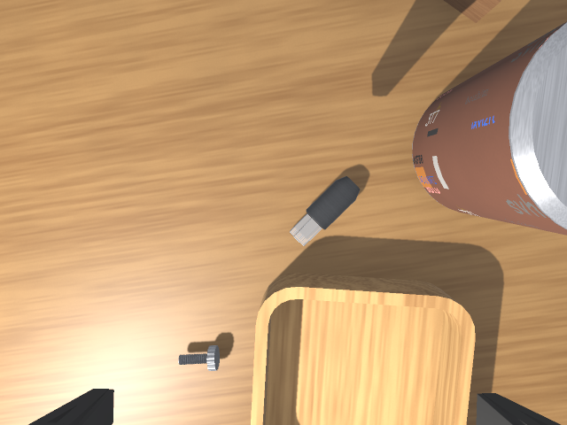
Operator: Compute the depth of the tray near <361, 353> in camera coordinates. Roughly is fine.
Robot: 9 inches
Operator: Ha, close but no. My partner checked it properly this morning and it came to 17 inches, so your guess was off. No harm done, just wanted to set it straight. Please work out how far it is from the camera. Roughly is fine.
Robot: 17 inches
